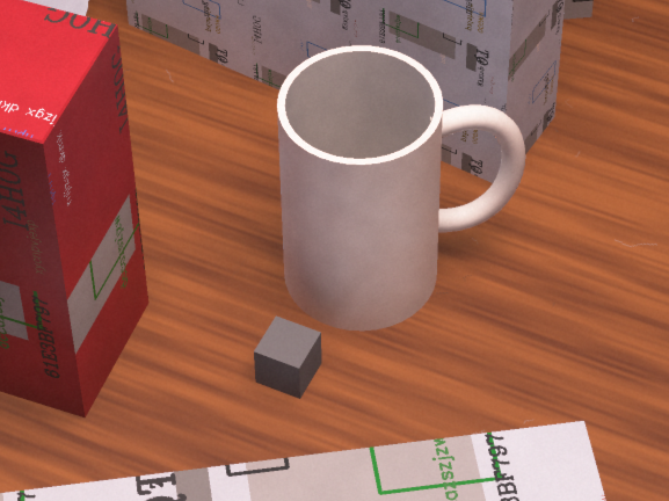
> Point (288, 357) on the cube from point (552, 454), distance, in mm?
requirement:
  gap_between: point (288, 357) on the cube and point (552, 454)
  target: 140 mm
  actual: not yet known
113
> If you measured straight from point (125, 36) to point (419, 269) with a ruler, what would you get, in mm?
216
